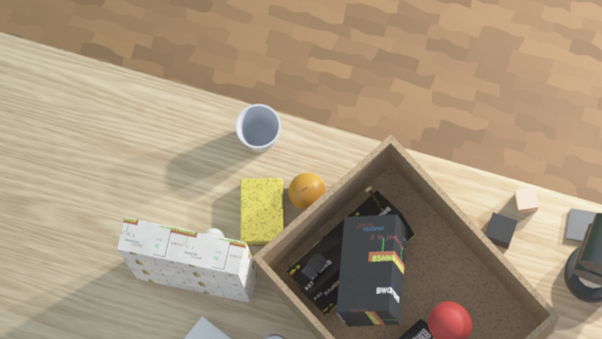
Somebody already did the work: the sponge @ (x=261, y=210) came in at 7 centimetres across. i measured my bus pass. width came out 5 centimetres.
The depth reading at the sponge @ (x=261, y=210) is 377 centimetres.
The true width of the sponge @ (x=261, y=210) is 7 centimetres.
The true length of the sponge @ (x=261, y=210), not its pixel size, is 11 centimetres.
